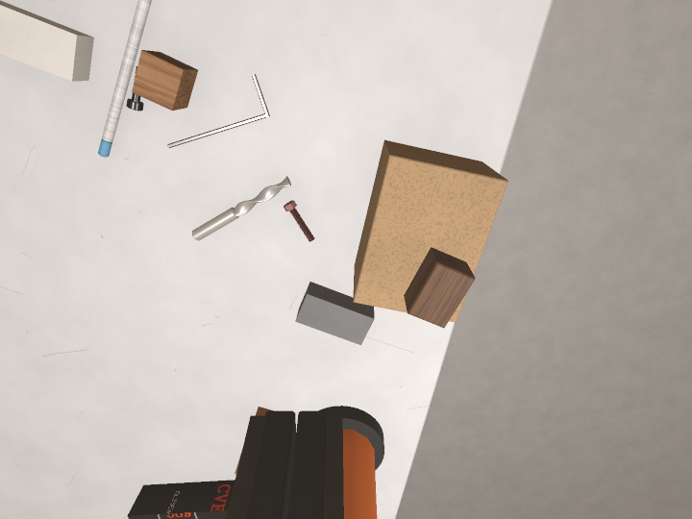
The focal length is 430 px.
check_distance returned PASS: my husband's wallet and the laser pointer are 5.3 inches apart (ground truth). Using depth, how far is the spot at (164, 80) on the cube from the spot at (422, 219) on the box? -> 7.9 inches
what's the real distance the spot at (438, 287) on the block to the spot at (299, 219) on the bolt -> 5.4 inches
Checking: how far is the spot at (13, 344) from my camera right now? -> 16.7 inches
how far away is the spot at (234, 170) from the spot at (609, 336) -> 53.4 inches
